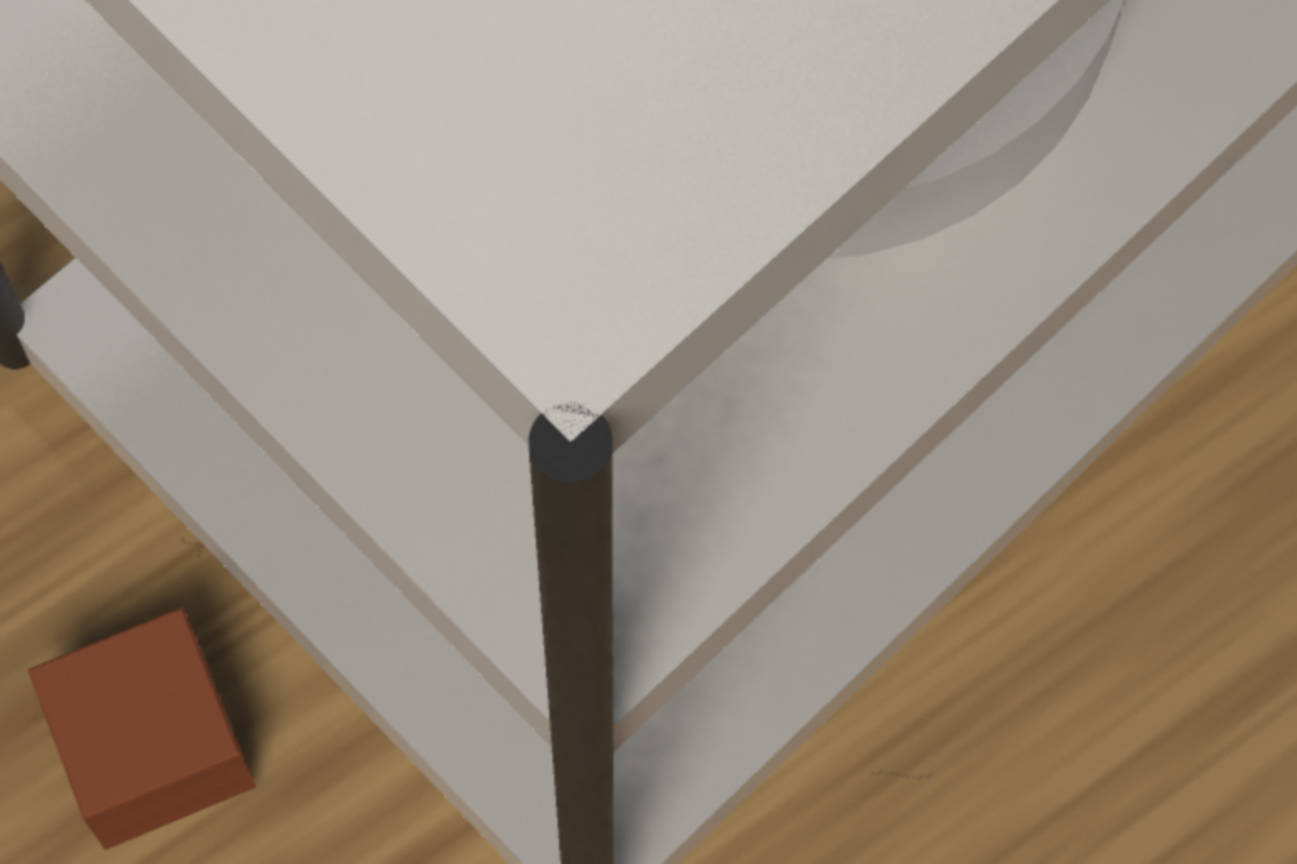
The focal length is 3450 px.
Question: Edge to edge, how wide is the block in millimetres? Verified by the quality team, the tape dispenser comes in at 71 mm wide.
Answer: ~30mm

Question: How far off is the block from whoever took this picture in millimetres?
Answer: ~626mm

